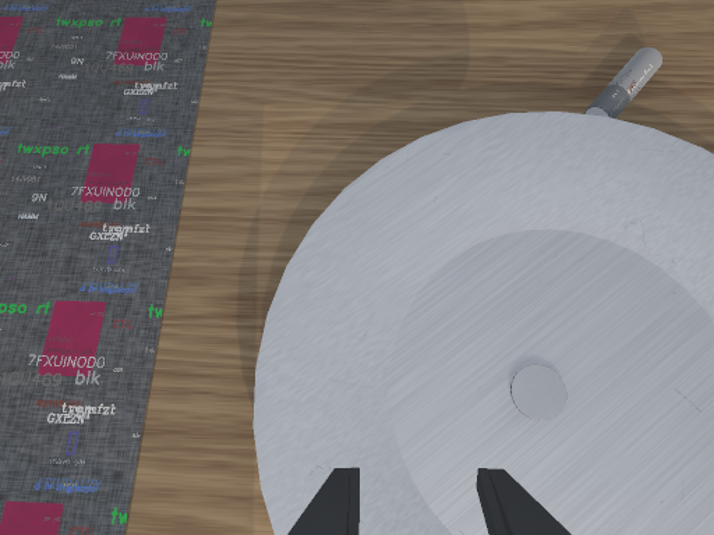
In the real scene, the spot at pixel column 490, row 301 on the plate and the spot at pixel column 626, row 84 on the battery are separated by 13.6 cm, point to point.
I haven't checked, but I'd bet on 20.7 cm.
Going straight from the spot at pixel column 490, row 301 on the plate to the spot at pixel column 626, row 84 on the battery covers 13.6 cm.
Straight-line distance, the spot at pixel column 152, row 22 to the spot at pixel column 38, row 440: 97 cm.
